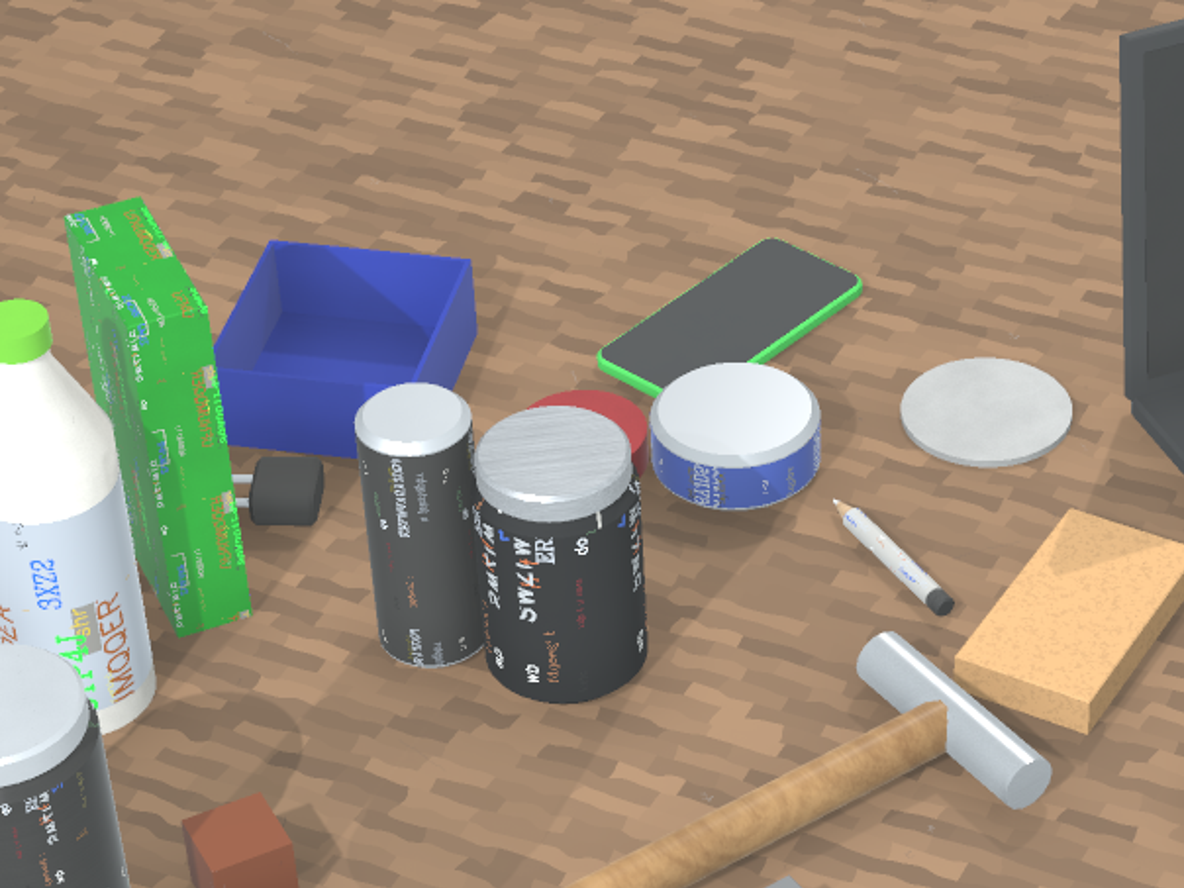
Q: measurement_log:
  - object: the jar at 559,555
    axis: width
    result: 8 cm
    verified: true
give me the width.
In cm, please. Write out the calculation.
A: Real size ≈ 8.0 cm (from the question)
No estimate is needed, so the answer is 8.0 cm.
